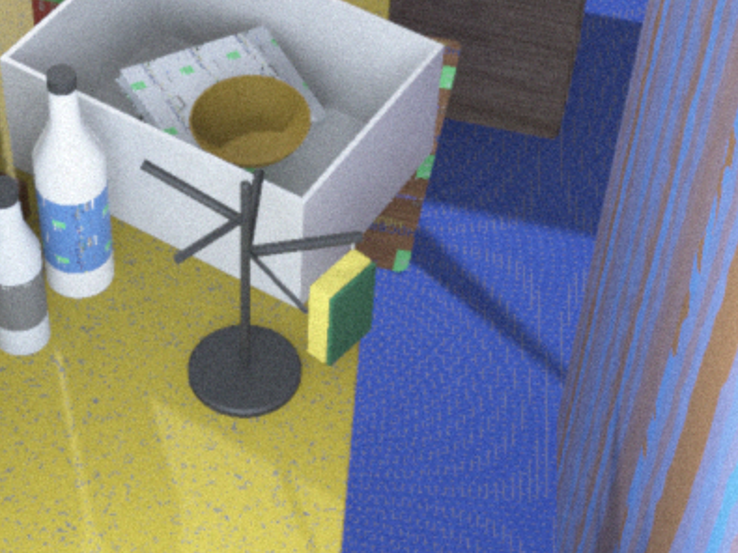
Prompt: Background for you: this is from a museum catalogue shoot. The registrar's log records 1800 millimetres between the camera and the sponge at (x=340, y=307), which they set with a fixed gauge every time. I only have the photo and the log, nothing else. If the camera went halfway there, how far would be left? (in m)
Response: 0.9

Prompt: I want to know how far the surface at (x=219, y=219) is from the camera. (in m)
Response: 1.97

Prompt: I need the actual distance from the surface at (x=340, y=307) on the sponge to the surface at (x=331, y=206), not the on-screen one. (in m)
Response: 0.18

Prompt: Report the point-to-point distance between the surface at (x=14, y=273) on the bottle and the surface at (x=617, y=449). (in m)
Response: 0.82

